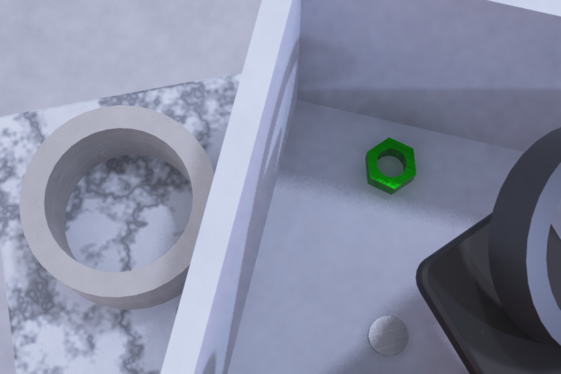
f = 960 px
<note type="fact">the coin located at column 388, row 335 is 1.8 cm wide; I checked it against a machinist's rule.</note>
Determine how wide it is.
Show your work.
Physical size ~ 1.8 cm (given)
No estimate is needed, so the answer is 1.8 cm.
